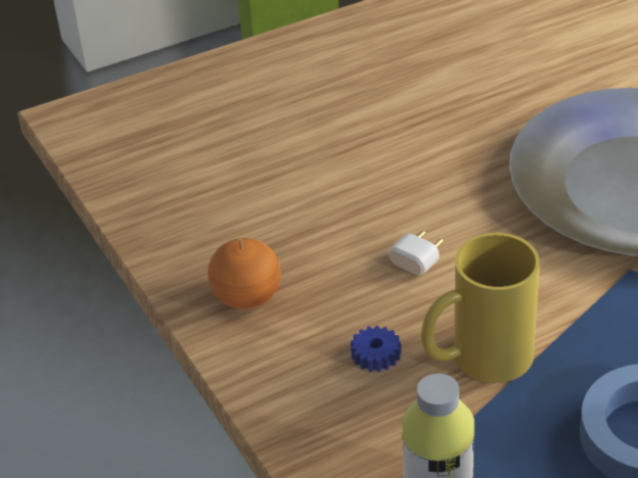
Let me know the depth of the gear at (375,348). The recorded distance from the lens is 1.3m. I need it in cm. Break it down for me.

Depth ≈ 130.0 cm (your figure)
So the depth is 130.0 cm.
